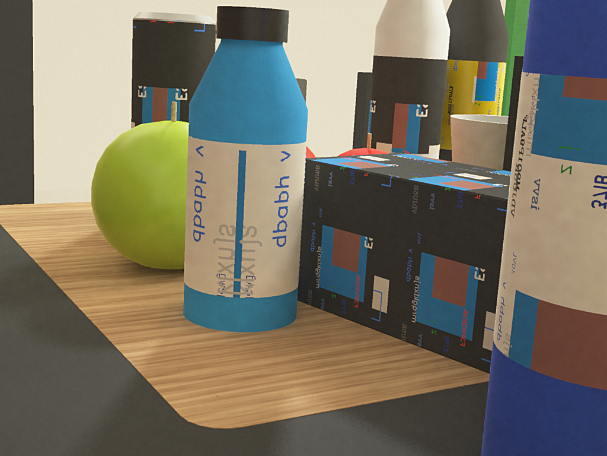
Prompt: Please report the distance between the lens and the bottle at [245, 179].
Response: 0.344 m

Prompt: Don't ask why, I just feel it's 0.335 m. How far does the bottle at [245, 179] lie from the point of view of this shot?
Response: 0.344 m

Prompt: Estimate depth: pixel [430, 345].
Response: 0.346 m

